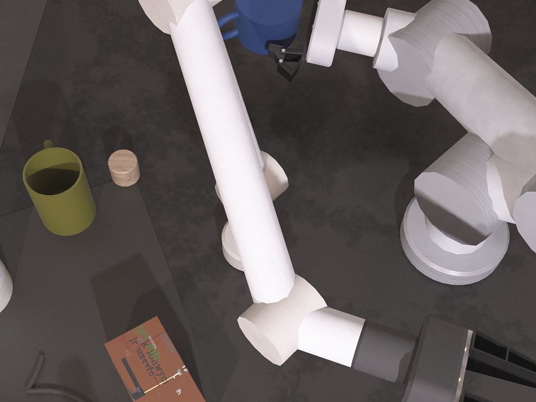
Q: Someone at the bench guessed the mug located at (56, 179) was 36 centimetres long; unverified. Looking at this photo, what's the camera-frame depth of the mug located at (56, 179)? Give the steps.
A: Actual size ≈ 12.0 cm
Edge pixels: (42, 150), (80, 232)
Size in the image = sqrt((80 - 42)^2 + (232 - 150)^2) = 90 px
Focal length ≈ 770 px
Depth = focal length * actual size / size in the image = 770 * 12.0 / 90 = 102.7 cm
